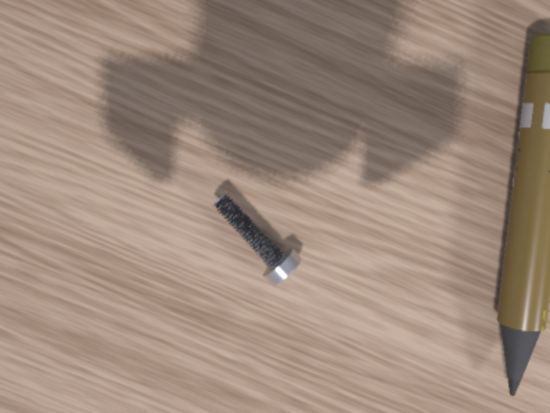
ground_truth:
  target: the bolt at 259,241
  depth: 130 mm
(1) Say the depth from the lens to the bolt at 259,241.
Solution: 130 mm from the camera.
